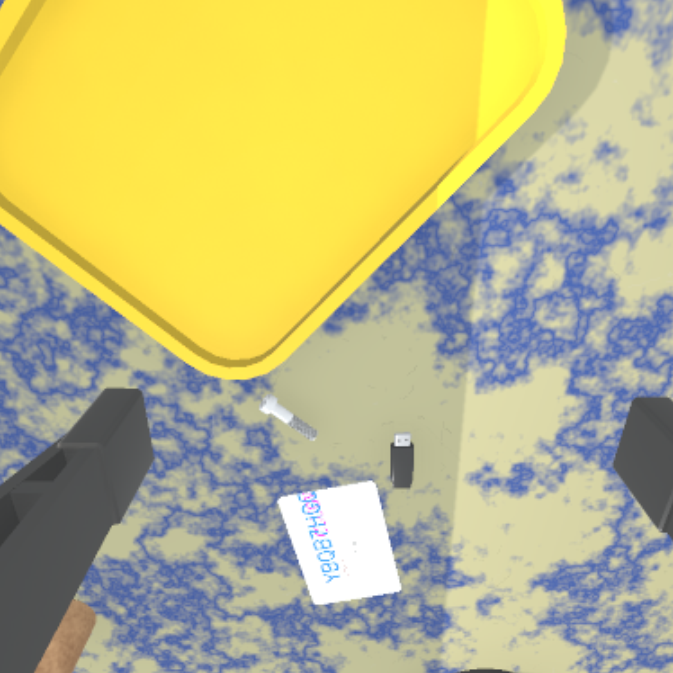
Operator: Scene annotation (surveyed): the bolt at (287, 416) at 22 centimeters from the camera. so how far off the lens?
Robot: 22 centimeters.
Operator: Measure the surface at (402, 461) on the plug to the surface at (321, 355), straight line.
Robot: 6.4 centimeters.
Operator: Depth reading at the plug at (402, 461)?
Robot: 23.2 centimeters.
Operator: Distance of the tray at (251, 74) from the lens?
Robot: 16.9 centimeters.
